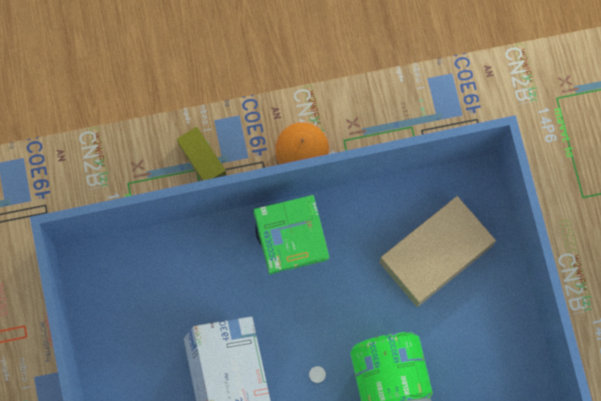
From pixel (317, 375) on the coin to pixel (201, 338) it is 0.5 ft.
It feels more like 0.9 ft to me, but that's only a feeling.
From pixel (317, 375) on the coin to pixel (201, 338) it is 0.5 ft.
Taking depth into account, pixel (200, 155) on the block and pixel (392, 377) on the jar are 1.3 ft apart.
